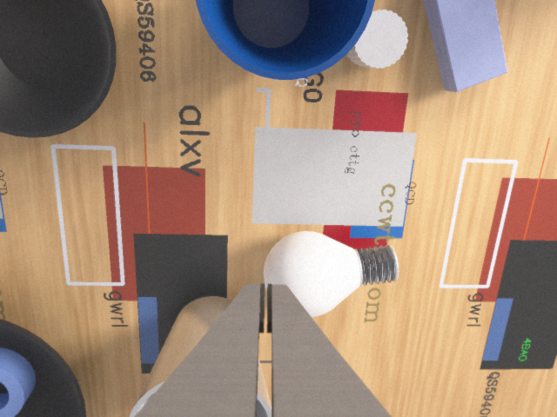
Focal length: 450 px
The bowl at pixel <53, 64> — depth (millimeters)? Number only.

268

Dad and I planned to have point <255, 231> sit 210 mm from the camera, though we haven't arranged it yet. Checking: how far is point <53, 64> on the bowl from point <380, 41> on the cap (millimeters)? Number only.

194

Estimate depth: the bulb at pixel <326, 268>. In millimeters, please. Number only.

274

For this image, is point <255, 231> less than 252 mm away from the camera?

no

